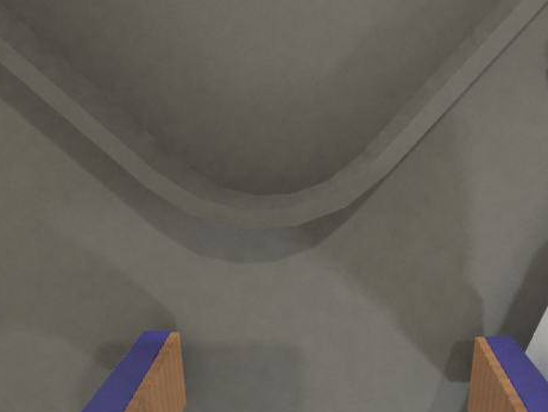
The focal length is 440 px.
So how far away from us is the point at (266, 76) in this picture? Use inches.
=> 4.2 inches.
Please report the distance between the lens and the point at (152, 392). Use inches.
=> 3.9 inches.
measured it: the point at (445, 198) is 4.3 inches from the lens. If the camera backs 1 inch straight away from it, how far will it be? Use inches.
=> 5.3 inches.
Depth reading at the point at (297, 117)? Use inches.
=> 4.1 inches.
